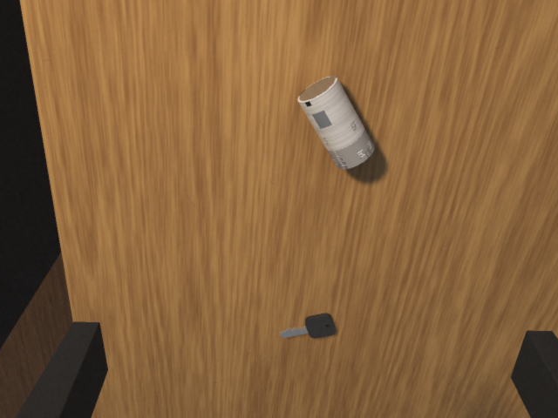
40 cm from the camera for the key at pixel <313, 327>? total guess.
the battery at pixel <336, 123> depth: 31 cm
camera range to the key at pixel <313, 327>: 42 cm
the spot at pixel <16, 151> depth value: 99 cm
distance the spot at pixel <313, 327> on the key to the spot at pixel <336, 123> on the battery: 18 cm
